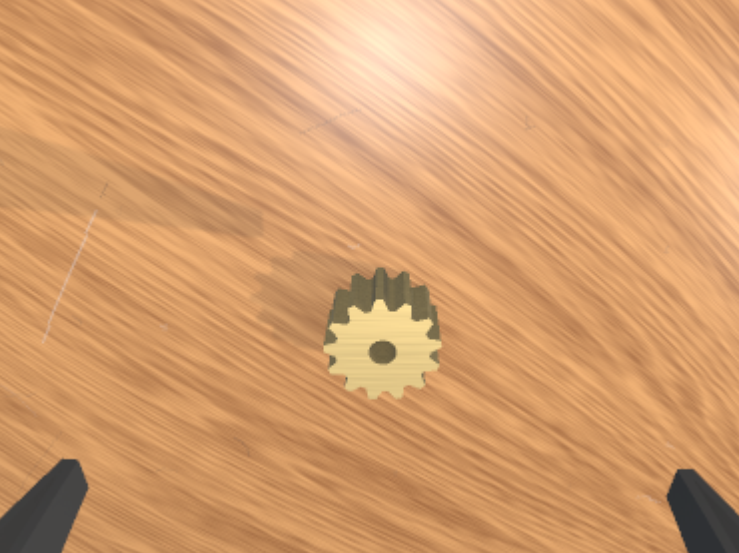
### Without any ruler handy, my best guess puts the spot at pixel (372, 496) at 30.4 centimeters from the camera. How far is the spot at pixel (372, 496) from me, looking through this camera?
20.1 centimeters

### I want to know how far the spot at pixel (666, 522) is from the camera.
20.7 centimeters

